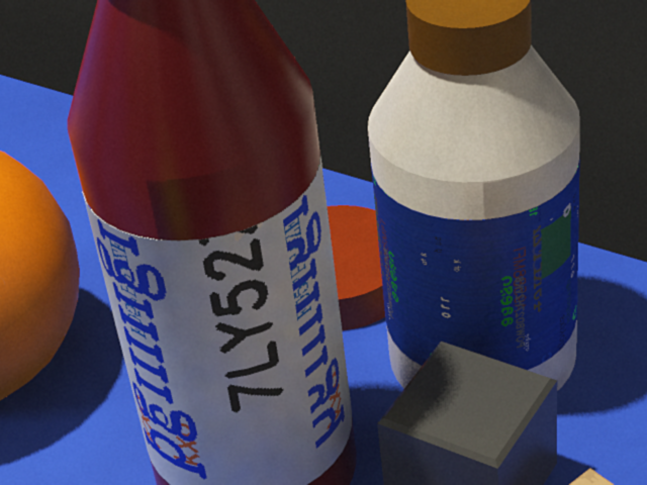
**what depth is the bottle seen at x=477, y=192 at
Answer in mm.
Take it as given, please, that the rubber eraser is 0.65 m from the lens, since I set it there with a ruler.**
roughly 350 millimetres

